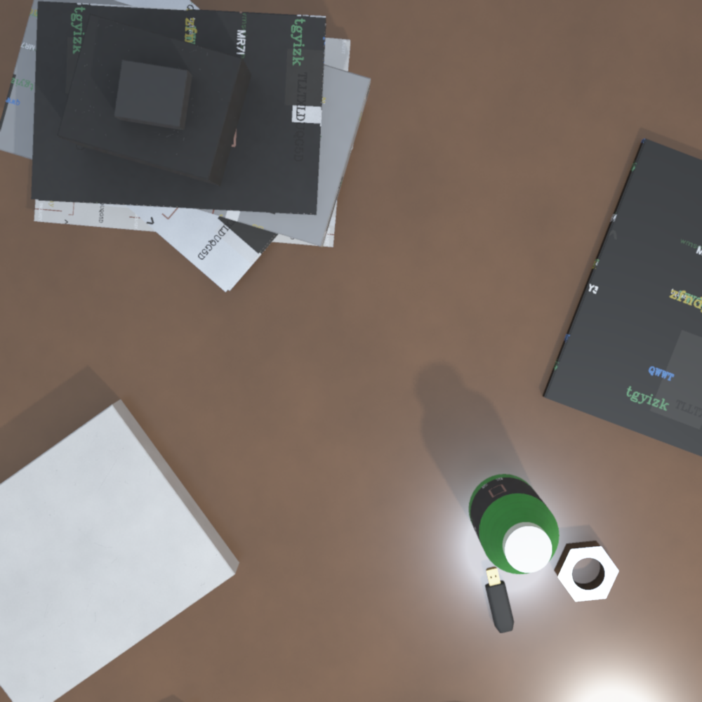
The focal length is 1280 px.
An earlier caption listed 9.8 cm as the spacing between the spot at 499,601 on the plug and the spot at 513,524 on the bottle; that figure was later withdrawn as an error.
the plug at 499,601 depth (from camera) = 94.3 cm.
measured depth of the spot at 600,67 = 92.6 cm.
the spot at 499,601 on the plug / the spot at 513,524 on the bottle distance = 13 cm.
